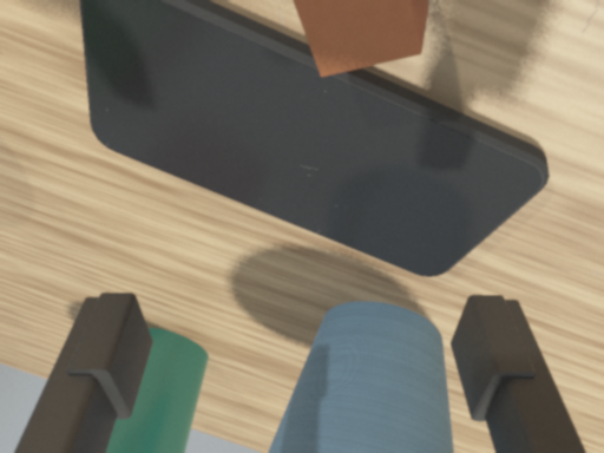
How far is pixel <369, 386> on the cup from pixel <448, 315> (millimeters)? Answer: 54 mm
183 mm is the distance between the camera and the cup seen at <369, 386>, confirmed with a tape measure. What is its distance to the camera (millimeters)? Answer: 183 mm
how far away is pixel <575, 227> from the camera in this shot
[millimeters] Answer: 151 mm
